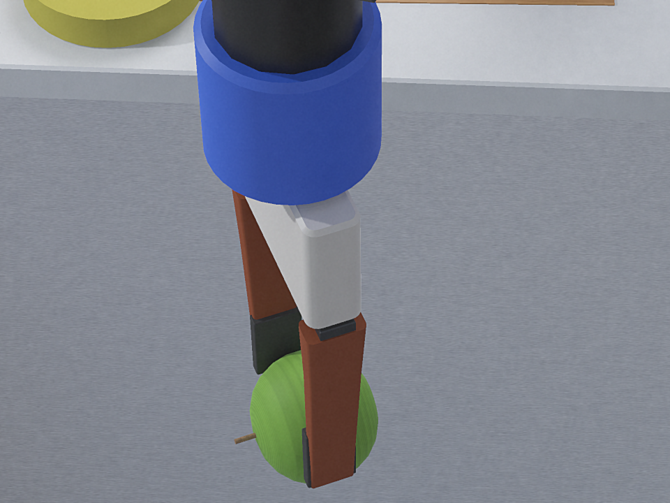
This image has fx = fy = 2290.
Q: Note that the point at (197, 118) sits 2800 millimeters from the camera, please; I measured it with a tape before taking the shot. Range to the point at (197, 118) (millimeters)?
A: 2800 millimeters
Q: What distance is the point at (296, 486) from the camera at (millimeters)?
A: 2455 millimeters
